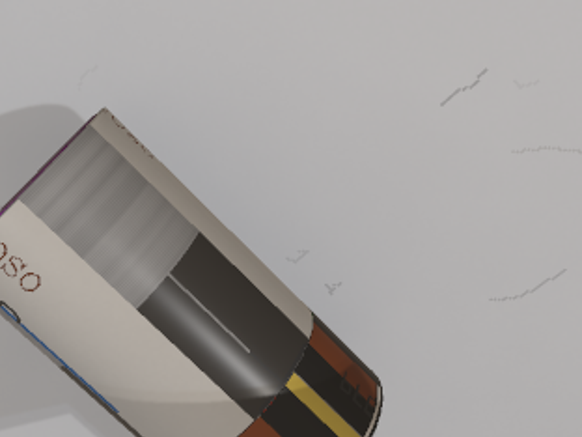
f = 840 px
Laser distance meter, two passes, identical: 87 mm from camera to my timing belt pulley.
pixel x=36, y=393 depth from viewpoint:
153 mm.
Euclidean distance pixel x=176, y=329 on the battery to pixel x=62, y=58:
49 mm.
